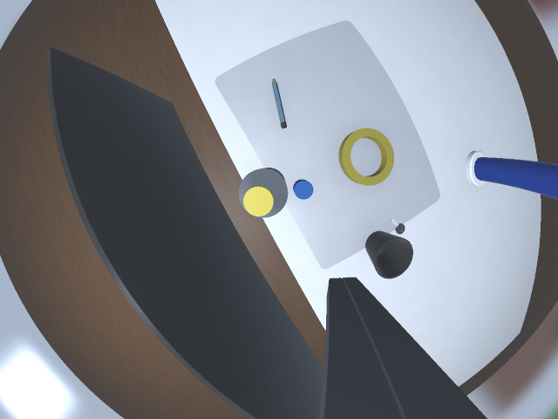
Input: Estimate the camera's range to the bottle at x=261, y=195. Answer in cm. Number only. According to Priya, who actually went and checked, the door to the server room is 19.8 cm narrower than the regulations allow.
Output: 21.5
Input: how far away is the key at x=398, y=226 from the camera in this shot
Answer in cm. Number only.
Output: 42.4
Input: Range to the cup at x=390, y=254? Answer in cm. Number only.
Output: 41.6
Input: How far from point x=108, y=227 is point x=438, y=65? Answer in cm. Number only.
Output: 82.1
